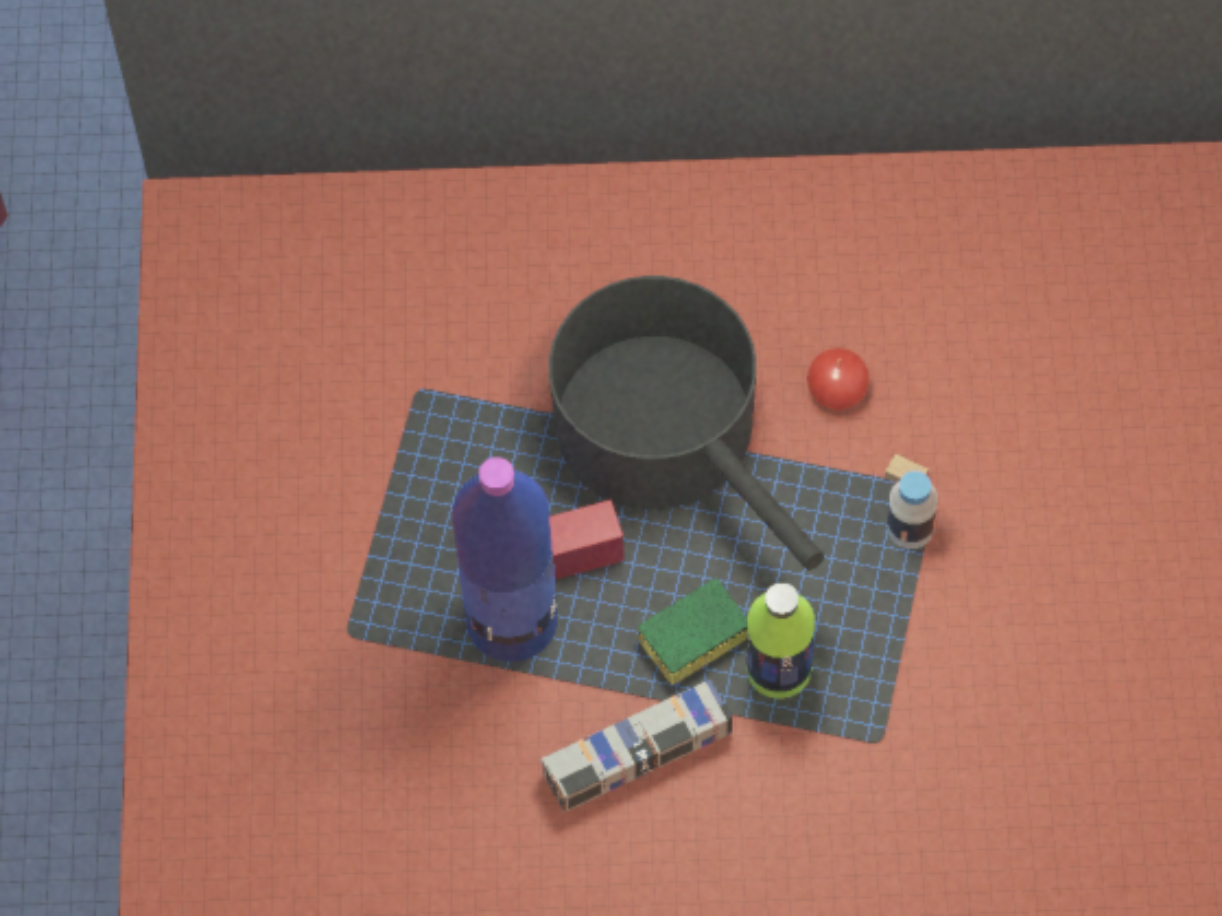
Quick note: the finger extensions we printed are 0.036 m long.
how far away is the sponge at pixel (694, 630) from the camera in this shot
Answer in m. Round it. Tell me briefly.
Along the camera's viewing axis, the sponge at pixel (694, 630) is 3.6 m out.
